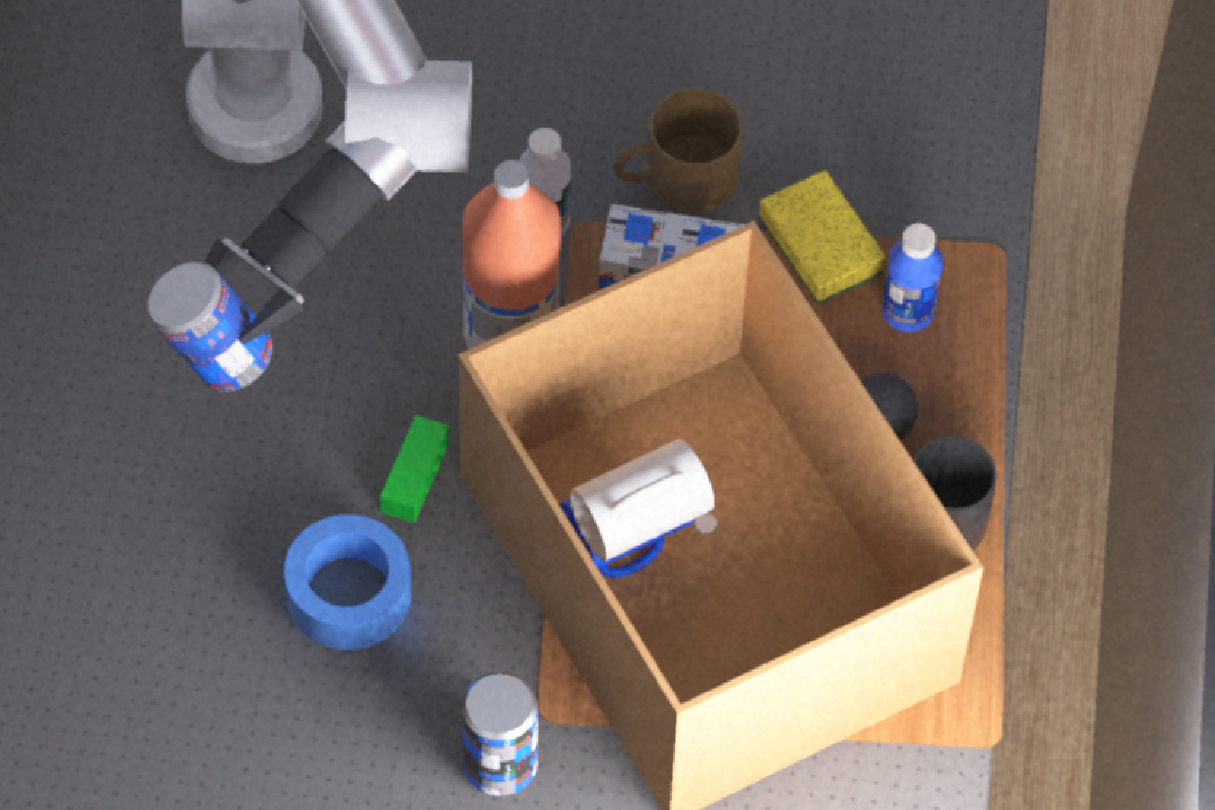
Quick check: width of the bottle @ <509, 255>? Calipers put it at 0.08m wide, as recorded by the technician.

0.08m wide.

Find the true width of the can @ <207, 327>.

0.07m wide.

